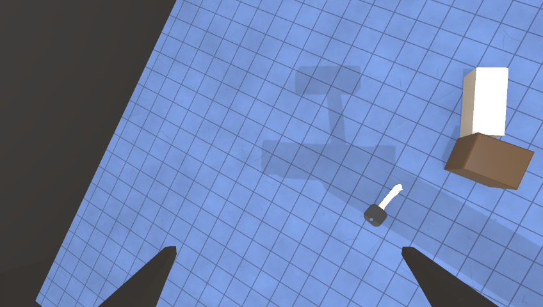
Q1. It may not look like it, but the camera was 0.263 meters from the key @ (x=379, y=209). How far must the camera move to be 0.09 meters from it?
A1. 0.173 meters

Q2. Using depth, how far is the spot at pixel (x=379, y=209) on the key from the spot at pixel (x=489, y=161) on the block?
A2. 0.089 meters

